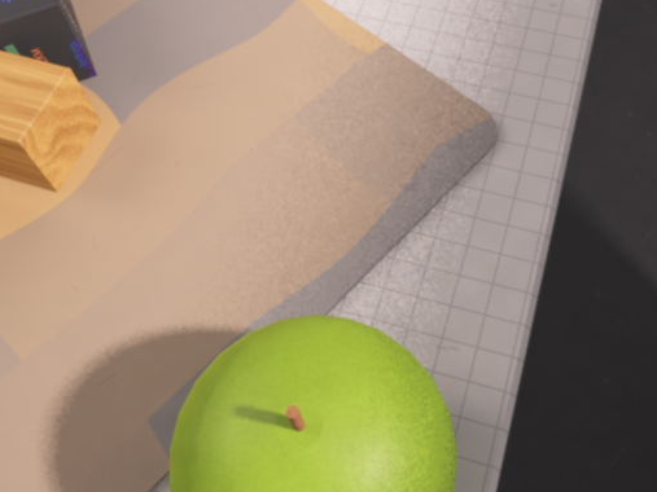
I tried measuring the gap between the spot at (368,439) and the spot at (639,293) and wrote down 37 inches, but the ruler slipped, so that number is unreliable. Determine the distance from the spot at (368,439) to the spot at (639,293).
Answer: 33.6 inches
